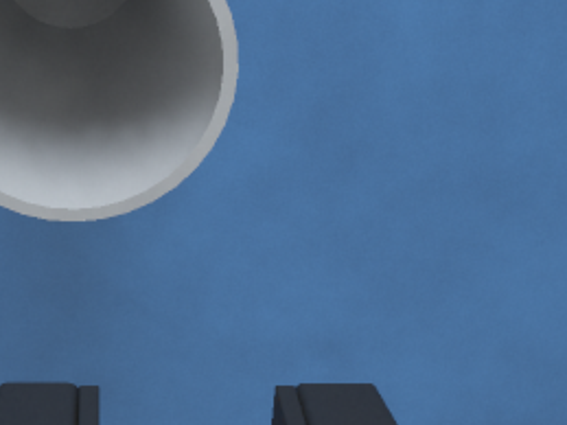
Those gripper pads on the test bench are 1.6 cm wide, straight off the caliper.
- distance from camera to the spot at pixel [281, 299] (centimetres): 37
